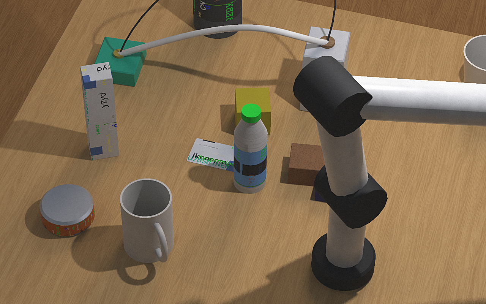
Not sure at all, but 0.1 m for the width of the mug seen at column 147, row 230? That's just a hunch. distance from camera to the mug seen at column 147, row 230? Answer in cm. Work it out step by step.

Real size ≈ 7.6 cm
Edge pixels: (122, 221), (172, 219)
Size in the image = √((172 - 122)² + (221 - 219)²) = 50 px
Focal length ≈ 1380 px
Depth = focal length × real size / size in the image = 1380 × 7.6 / 50 = 209.8 cm
